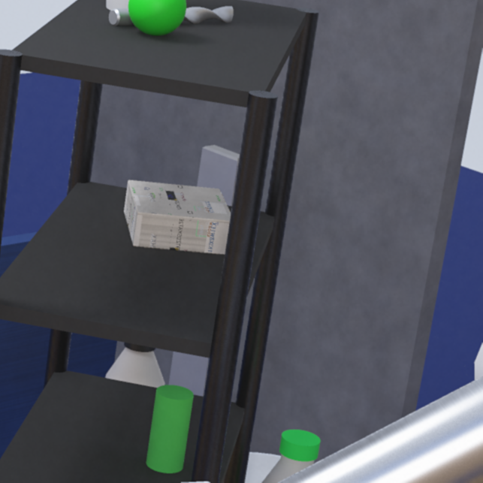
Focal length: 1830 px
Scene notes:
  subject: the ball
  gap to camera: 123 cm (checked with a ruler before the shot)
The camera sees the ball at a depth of 123 cm.
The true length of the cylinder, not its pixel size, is 6 cm.
